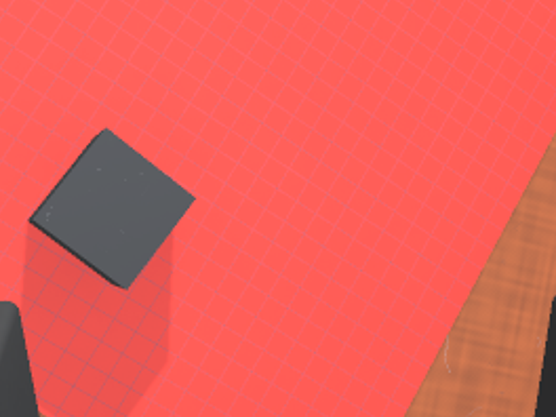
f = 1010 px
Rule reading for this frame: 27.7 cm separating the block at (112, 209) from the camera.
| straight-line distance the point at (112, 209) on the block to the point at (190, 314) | 5.4 cm. |
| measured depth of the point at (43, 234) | 30.3 cm. |
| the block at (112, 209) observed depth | 27.7 cm. |
